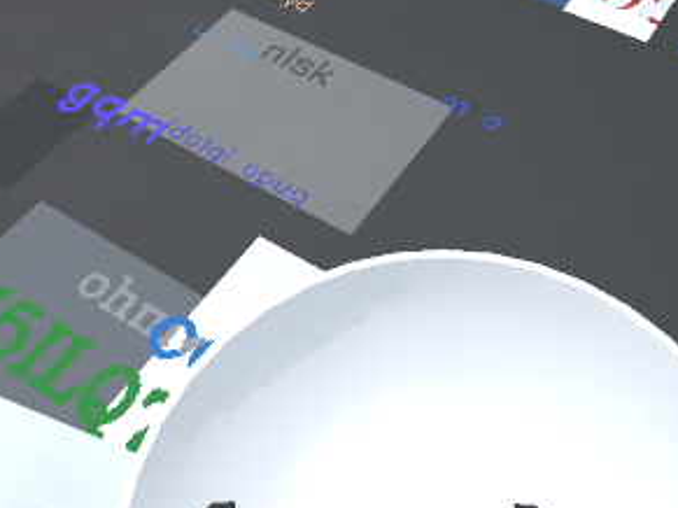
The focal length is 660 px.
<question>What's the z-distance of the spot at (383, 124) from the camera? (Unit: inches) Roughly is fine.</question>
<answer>Approximately 12 inches</answer>
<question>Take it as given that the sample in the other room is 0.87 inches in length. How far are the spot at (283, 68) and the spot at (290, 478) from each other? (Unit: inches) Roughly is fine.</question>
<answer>Approximately 8 inches</answer>
